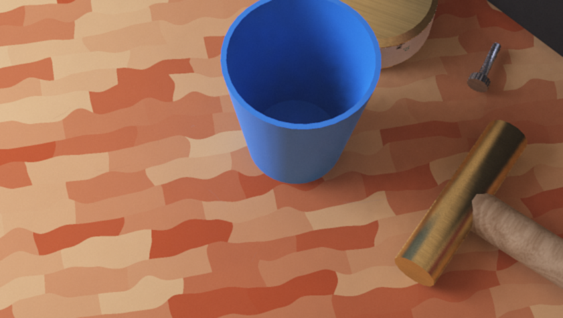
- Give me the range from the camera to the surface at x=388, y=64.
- 593 mm
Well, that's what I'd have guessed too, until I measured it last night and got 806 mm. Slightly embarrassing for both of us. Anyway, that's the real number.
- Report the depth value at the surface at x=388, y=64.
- 806 mm
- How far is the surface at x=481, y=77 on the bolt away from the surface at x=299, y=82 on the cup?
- 160 mm
